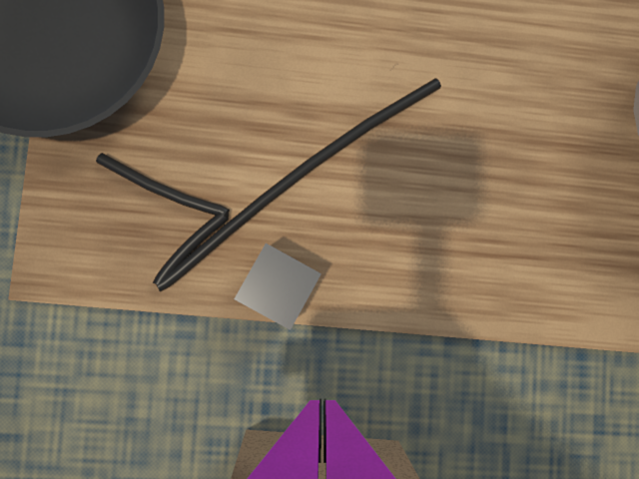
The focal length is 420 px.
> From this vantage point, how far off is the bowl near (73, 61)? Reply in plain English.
The camera sees the bowl near (73, 61) at a depth of 21.3 centimetres.
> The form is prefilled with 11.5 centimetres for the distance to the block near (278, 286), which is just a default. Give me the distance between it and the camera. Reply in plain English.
The block near (278, 286) has a depth from the camera of 18.8 centimetres.
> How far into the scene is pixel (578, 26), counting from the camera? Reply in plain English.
Pixel (578, 26) sits 23.2 centimetres from the camera.
